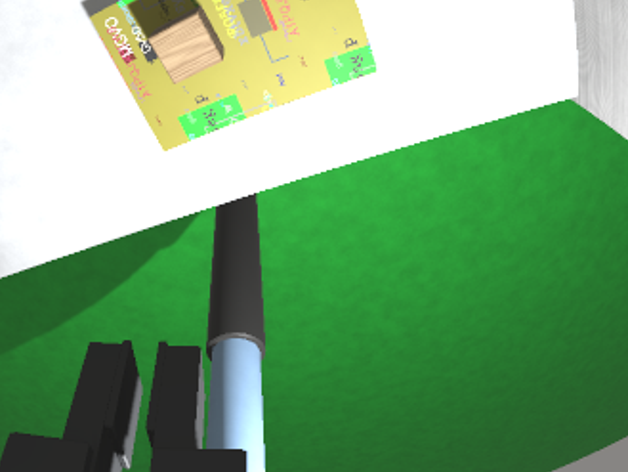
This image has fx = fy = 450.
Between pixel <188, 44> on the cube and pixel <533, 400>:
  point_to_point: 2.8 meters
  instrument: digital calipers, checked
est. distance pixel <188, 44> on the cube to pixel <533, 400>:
2.8 meters
